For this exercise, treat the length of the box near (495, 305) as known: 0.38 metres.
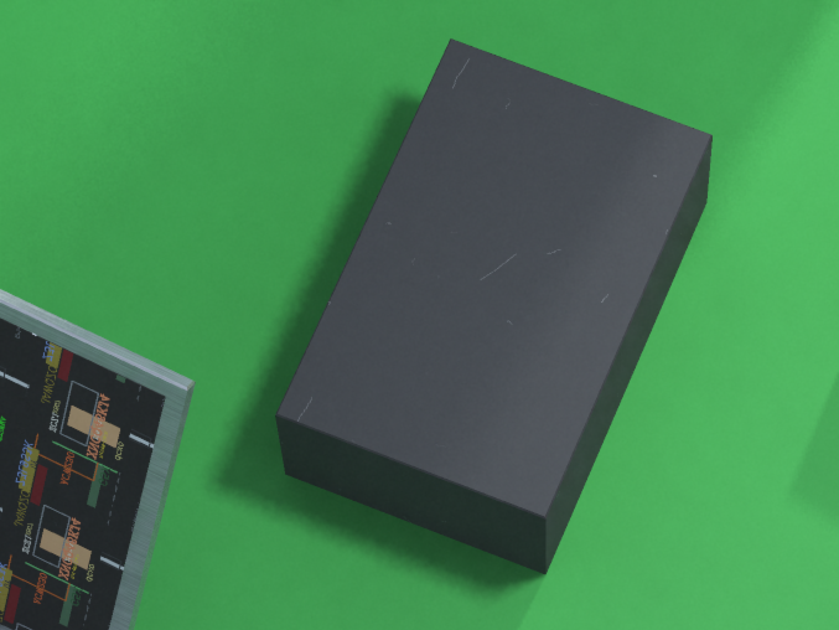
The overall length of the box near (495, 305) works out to 0.38 metres.
